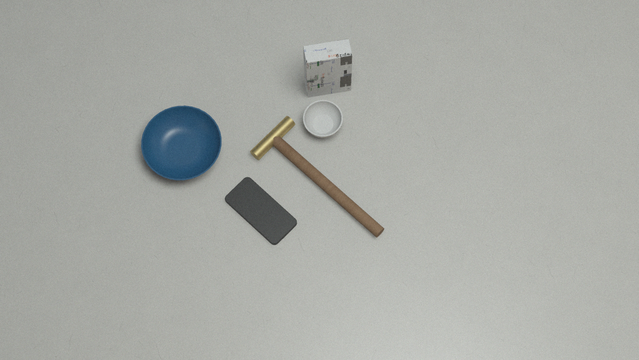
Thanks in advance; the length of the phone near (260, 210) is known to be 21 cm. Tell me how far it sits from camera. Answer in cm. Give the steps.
Actual size = 21.0 cm (from the question)
Endpoints: (235, 187), (287, 234)
Apparent size = sqrt((287 - 235)^2 + (234 - 187)^2) = 70 px
Focal length: about 1270 px
Distance from the camera = focal length * actual size / apparent size = 1270 * 21.0 / 70 = 381.0 cm
